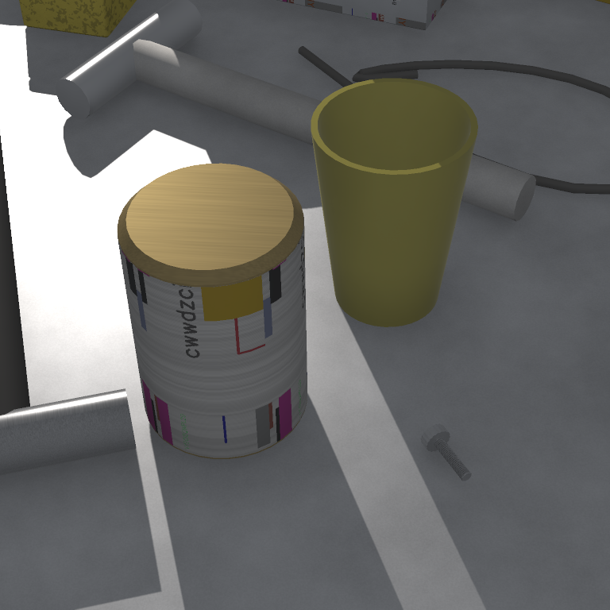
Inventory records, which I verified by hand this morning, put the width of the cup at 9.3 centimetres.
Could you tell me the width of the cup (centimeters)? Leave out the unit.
9.3

